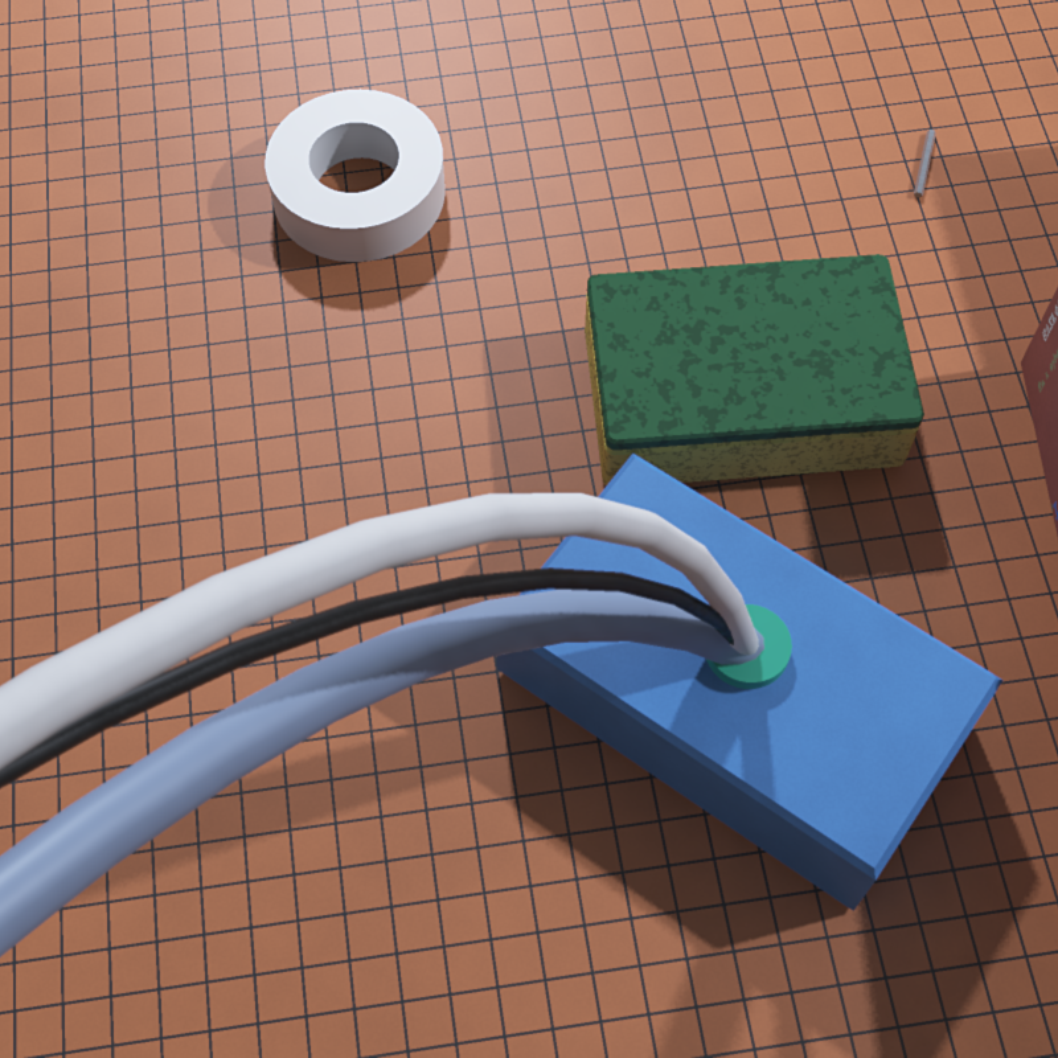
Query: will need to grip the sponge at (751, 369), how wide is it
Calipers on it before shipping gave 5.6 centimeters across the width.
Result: I'll go with the given 5.6 centimeters.
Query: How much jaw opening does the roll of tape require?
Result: 4.9 centimeters
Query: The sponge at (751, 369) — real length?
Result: 8.1 centimeters.
